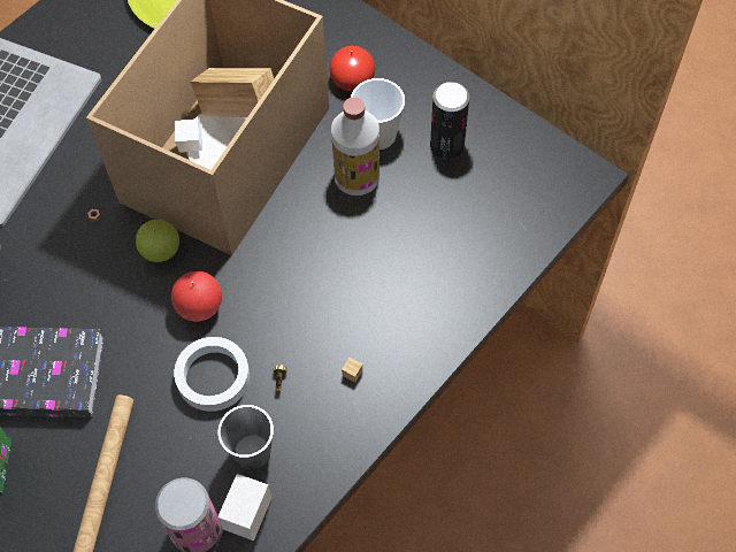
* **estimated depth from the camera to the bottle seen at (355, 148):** 5.4 ft
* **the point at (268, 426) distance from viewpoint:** 5 ft
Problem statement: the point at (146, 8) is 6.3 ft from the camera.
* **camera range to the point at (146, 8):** 6.3 ft
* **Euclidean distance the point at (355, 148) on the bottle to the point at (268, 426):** 1.4 ft
